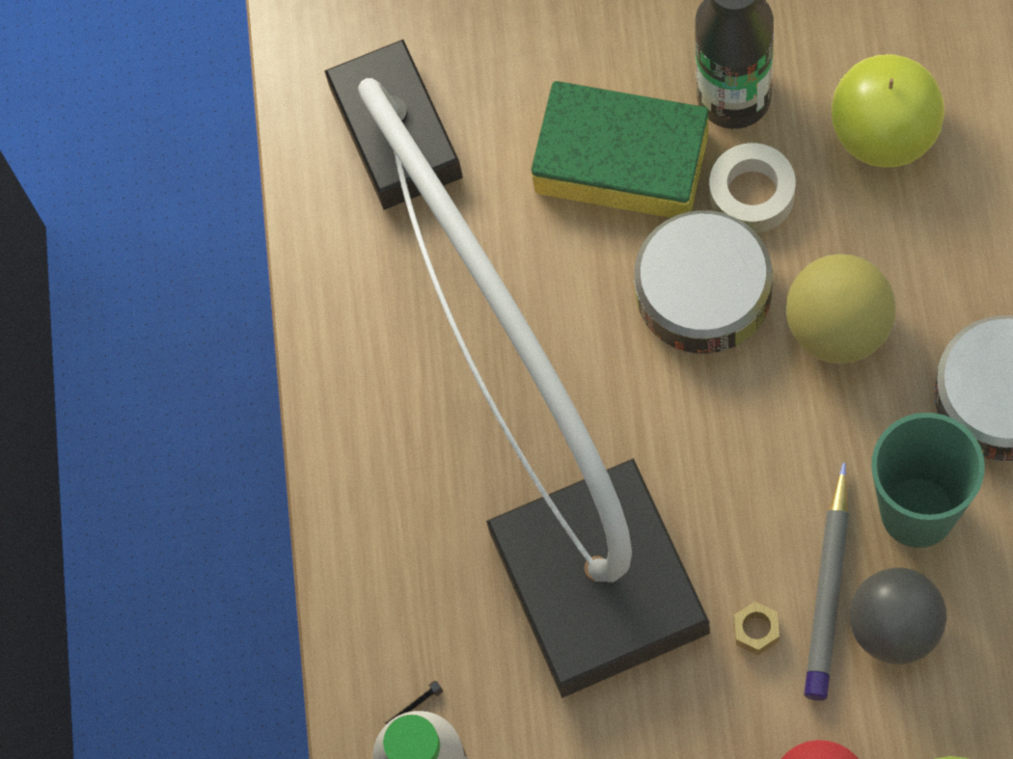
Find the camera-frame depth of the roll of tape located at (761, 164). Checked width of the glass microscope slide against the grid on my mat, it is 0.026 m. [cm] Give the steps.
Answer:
Real size ≈ 5.6 cm
Opposite edges: (714, 164), (792, 204)
Size in pixels = √((792 - 714)² + (204 - 164)²) = 88 px
Focal length ≈ 2690 px
Depth = focal length · real size / size in pixels = 2690 · 5.6 / 88 = 171.2 cm
